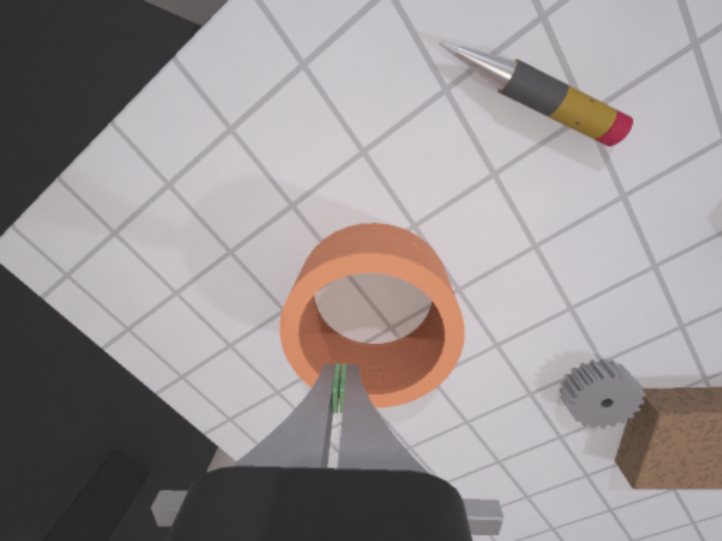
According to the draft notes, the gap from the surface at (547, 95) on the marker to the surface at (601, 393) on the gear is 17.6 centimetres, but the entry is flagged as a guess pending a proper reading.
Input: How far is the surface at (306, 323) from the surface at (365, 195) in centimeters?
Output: Roughly 8.1 centimetres
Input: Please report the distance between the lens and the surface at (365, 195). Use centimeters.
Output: Roughly 20.4 centimetres
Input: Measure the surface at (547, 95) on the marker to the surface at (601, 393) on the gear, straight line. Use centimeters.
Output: Roughly 18.8 centimetres
